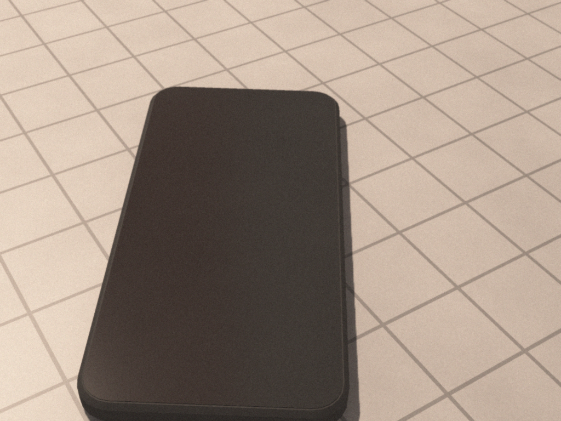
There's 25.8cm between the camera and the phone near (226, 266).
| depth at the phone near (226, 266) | 25.8cm. |
